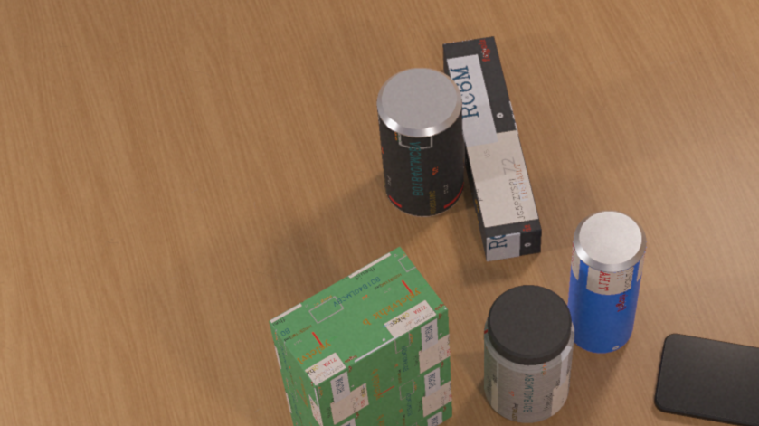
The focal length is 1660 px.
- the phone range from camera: 51 inches.
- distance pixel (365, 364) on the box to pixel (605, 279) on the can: 8 inches.
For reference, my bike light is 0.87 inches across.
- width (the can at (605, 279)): 2 inches.
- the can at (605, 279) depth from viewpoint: 47 inches.
